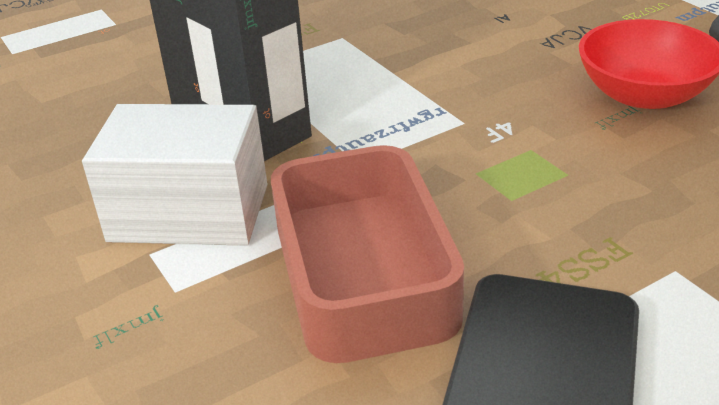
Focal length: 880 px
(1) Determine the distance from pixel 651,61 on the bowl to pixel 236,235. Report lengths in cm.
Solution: about 27.7 centimetres
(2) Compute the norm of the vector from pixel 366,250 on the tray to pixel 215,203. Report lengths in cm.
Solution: about 7.3 centimetres
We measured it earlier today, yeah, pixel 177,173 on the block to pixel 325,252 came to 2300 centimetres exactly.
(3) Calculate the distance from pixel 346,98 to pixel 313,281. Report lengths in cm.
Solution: about 16.6 centimetres
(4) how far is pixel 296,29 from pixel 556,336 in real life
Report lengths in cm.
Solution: about 20.7 centimetres
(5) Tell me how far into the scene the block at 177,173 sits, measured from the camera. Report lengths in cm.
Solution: about 39.8 centimetres
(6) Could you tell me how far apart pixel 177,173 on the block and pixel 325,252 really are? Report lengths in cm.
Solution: That 2300 centimetres doesn't fit this picture. I'd estimate 7.6 centimetres.
